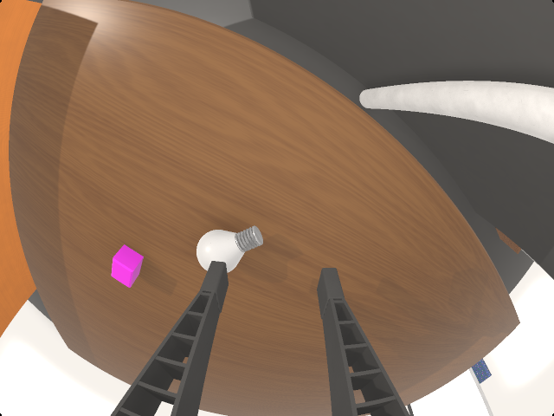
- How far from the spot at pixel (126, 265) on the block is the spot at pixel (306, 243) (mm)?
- 152 millimeters.
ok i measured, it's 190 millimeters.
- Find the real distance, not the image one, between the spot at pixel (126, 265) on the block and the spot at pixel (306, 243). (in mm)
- 190 millimeters.
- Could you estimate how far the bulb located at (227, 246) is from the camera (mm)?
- 165 millimeters.
